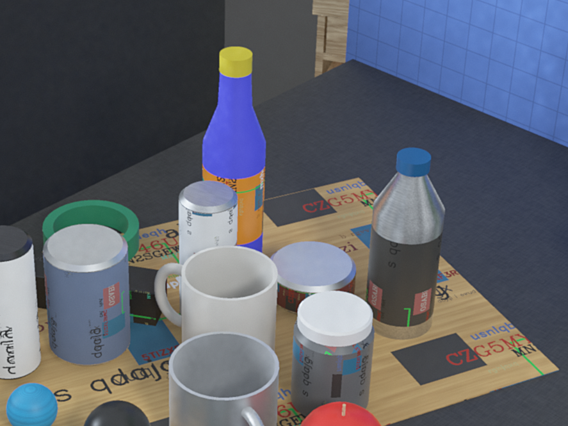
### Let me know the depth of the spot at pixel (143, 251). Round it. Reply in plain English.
The camera is 143cm from the spot at pixel (143, 251).

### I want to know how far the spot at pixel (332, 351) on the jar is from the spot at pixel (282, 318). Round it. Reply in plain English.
I'd say 18cm.

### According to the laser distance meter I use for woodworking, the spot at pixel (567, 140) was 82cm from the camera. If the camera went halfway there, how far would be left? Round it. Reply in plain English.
That would be 41cm.

